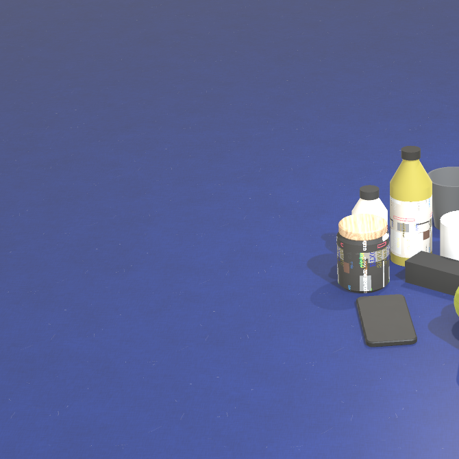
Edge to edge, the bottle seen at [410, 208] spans 0.2 ft.
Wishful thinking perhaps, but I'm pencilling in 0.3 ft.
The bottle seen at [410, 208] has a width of 0.2 ft.
